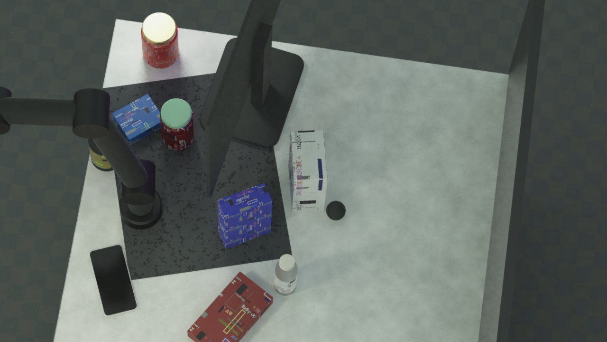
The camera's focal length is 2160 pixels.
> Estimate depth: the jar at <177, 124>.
4.31m
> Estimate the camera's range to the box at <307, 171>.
4.23m
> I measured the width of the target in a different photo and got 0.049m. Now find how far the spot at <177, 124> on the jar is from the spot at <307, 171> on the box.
0.29m
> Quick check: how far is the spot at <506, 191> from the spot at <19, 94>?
1.52m
